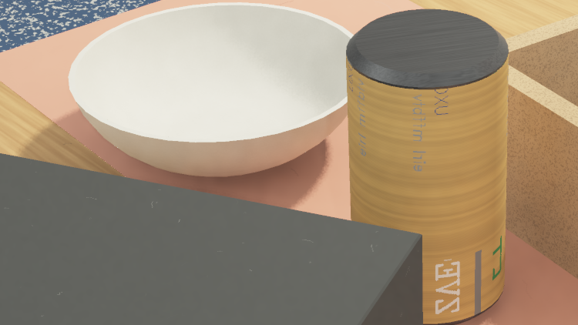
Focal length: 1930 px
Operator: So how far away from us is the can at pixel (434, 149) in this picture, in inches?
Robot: 30.2 inches.
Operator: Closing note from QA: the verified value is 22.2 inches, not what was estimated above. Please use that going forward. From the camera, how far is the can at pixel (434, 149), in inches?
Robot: 22.2 inches.
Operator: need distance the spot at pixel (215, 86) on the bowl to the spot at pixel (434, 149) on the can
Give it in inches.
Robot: 7.2 inches.
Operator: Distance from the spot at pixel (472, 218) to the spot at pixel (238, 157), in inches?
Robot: 4.1 inches.
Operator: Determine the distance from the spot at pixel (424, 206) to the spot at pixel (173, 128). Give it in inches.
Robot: 6.4 inches.
